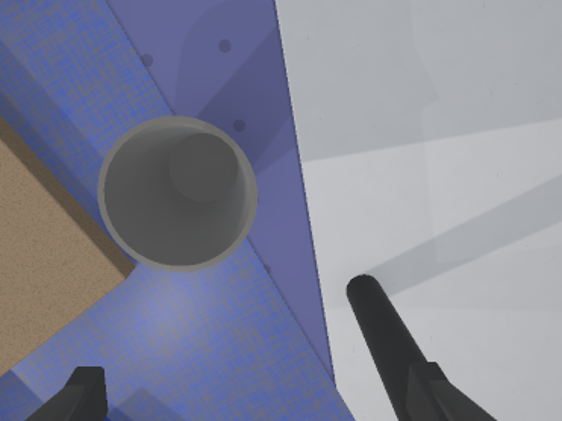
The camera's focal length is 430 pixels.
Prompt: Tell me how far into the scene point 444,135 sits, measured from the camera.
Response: approx. 1042 mm

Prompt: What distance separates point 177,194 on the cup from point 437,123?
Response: approx. 904 mm

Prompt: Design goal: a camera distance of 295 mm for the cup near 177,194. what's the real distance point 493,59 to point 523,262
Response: approx. 515 mm

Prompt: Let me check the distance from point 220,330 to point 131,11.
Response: approx. 218 mm

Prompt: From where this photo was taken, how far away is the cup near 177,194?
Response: approx. 269 mm

